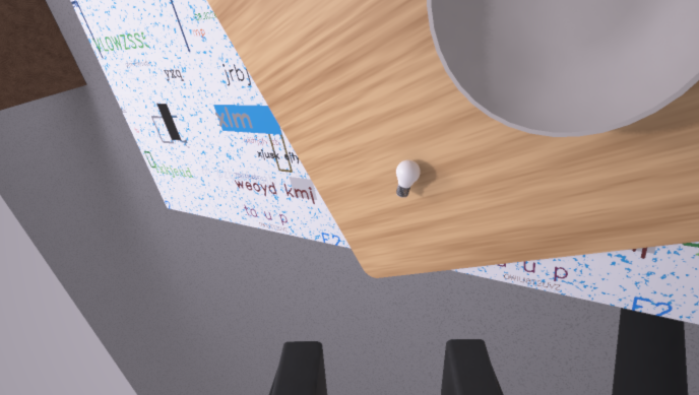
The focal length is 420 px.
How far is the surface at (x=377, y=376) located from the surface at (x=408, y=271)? 1761 millimetres
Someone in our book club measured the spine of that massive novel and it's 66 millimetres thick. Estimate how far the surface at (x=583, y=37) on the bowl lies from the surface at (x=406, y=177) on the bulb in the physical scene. 164 millimetres
